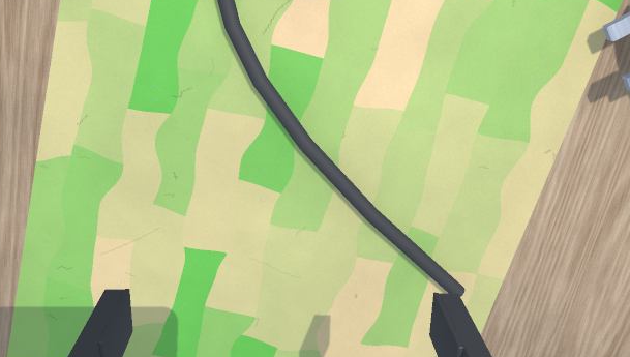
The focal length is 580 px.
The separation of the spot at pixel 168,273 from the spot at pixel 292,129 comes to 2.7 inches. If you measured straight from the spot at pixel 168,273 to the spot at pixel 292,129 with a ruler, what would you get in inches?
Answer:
The Euclidean distance from the spot at pixel 168,273 to the spot at pixel 292,129 measures 2.7 inches.
